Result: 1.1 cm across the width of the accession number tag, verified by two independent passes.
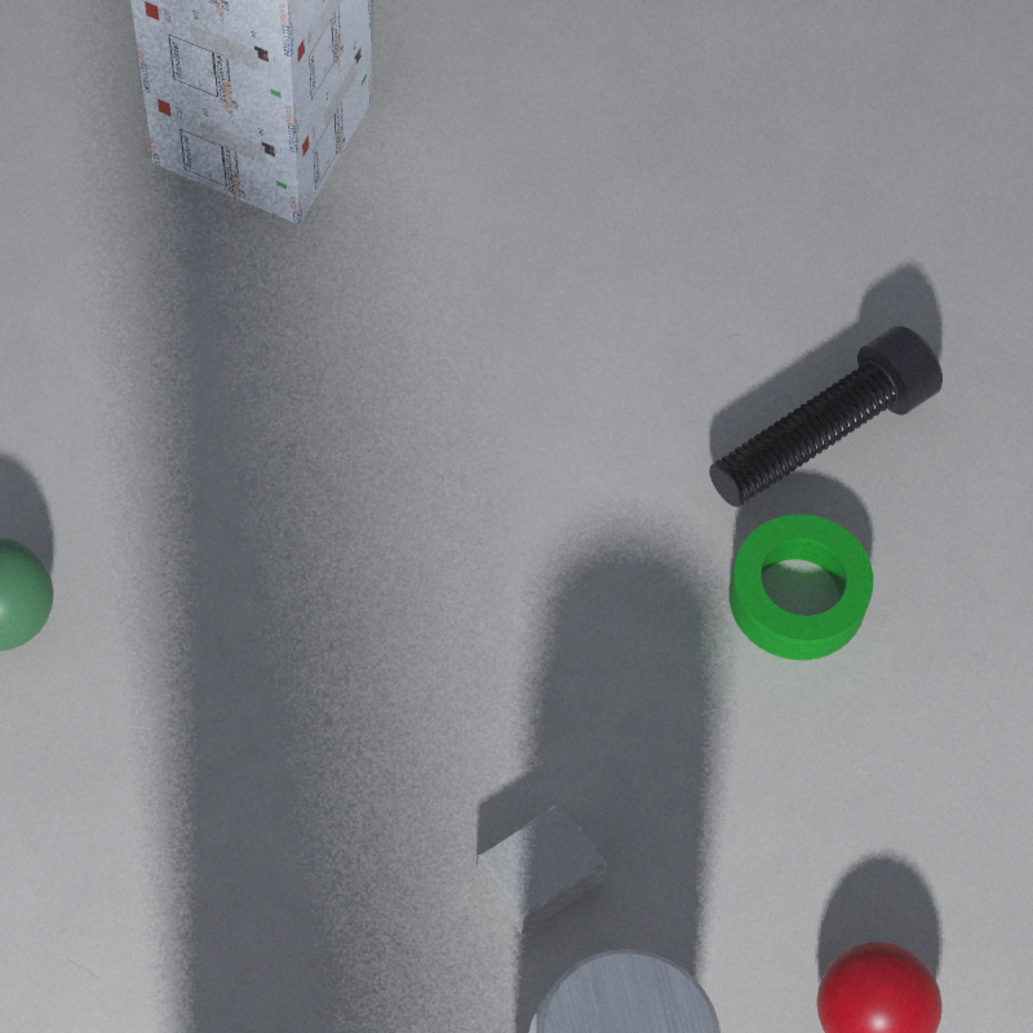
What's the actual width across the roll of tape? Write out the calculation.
Depth ≈ 105.7 cm
Edge pixels: (735, 565), (866, 609)
Span in pixels = √((866 - 735)² + (609 - 565)²) = 138 px
Focal length ≈ 2830 px
Physical span = depth · span in pixels / focal length = 105.7 · 138 / 2830 = 5.2 cm
